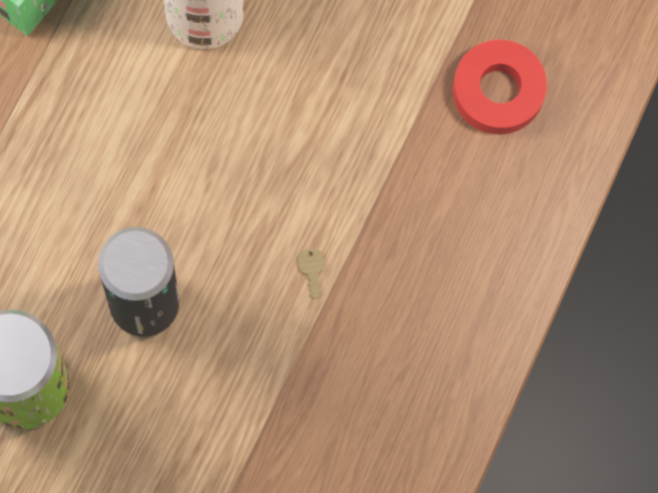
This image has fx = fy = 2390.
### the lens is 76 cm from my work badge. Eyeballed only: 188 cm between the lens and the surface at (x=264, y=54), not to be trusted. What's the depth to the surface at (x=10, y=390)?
About 165 cm

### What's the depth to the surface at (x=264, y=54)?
About 185 cm

